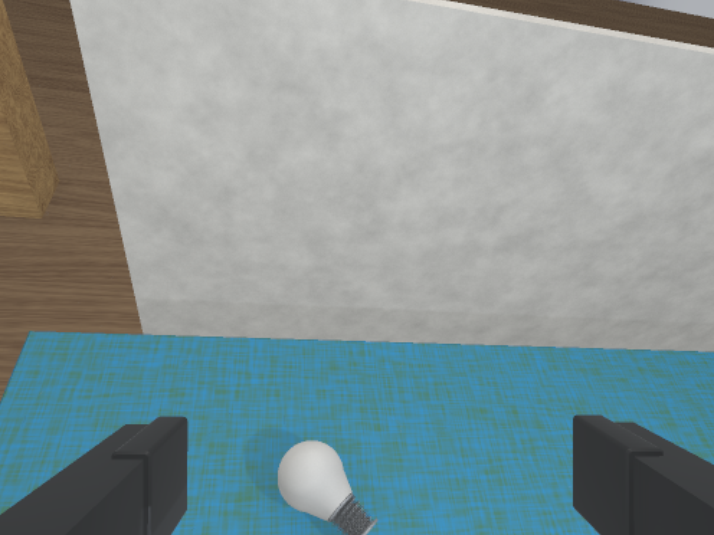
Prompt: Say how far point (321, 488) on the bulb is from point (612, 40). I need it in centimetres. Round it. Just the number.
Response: 58

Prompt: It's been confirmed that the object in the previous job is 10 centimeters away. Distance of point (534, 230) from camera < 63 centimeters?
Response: No

